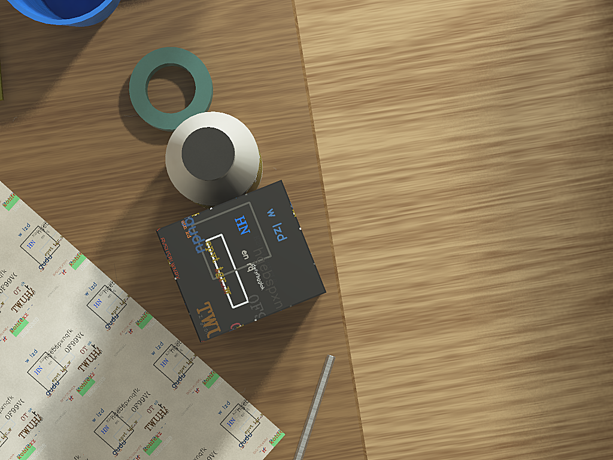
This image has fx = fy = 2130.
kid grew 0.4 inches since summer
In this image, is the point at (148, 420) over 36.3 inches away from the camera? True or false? true
